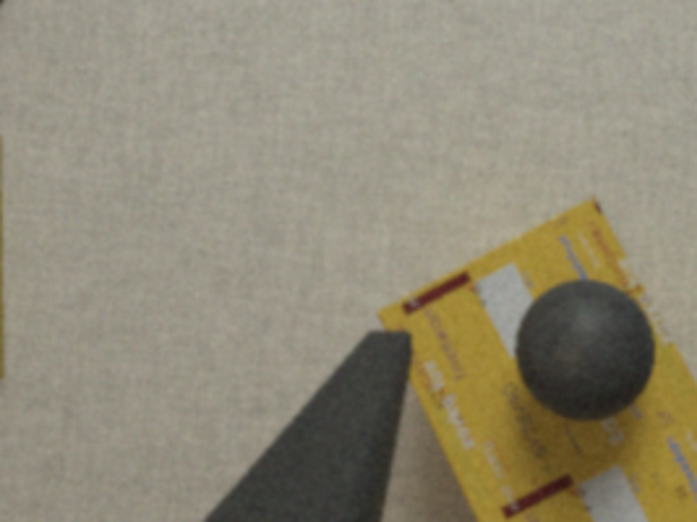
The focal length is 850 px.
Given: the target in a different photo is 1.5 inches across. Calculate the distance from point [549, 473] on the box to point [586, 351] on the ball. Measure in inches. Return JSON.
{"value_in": 2.2}
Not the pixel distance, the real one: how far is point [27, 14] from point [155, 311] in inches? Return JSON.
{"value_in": 6.1}
